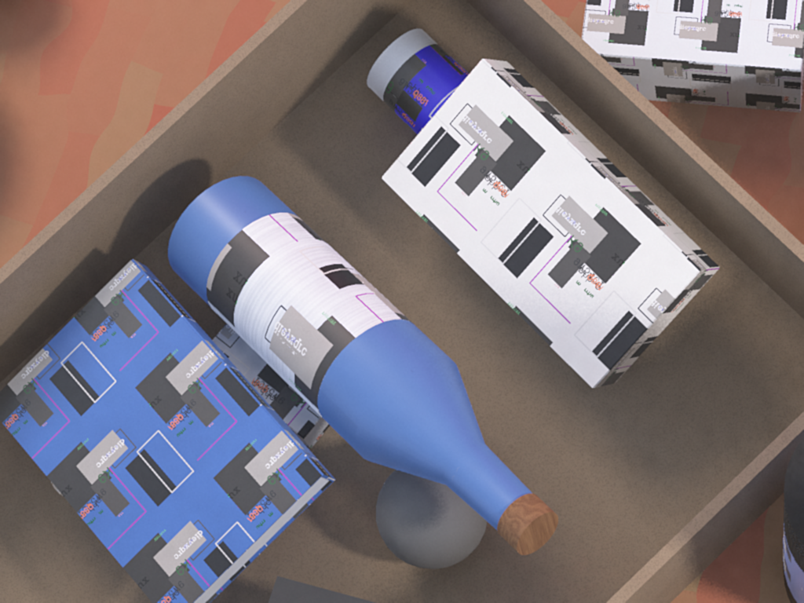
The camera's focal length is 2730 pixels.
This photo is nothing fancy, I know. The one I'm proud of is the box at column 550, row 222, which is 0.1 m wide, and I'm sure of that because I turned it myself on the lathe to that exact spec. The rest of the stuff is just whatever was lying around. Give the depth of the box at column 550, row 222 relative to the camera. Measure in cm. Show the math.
True size ≈ 10.0 cm (from the question)
Edges: (488, 283), (608, 159)
Size in pixels = sqrt((608 - 488)^2 + (283 - 159)^2) = 173 px
Depth = focal length * true size / size in pixels = 2730 * 10.0 / 173 = 157.8 cm
